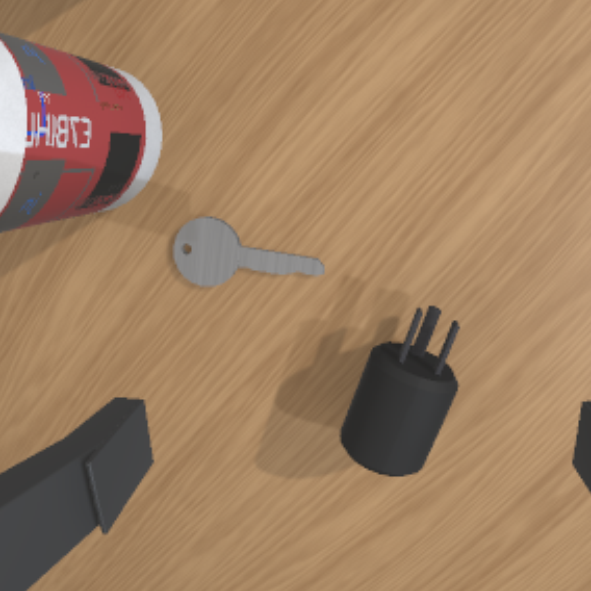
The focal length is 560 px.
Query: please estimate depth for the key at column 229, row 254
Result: around 20.3 centimeters
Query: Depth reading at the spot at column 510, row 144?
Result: around 18.2 centimeters
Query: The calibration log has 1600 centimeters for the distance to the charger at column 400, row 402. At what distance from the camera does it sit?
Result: About 17.2 centimeters, going by the photo. Is 1600 centimeters a typo?
